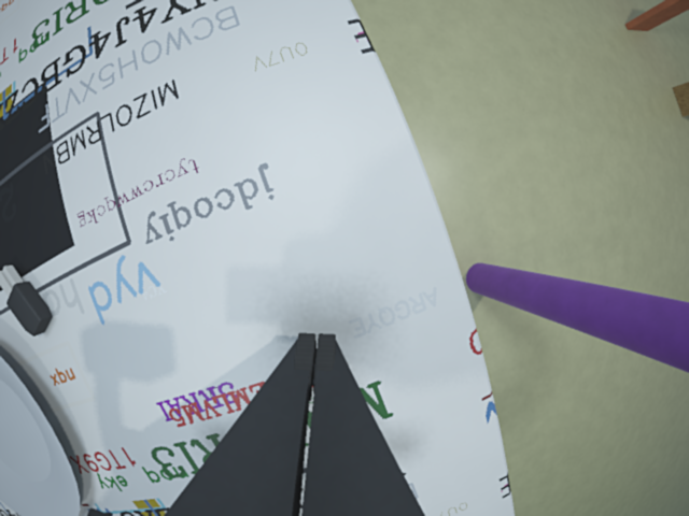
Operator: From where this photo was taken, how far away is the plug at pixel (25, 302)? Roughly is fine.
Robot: 5 inches
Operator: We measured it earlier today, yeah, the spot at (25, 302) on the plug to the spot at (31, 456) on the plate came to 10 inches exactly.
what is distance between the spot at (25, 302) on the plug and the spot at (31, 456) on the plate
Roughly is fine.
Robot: 10 inches
